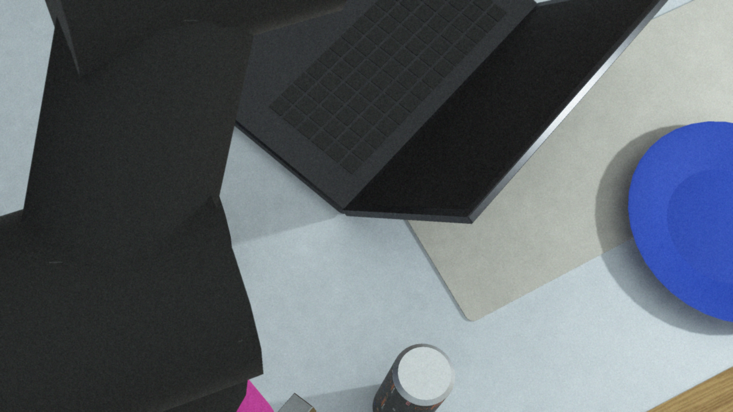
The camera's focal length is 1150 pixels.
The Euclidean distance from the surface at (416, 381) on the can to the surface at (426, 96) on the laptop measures 357 millimeters.
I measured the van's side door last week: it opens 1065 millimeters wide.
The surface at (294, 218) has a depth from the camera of 1135 millimeters.
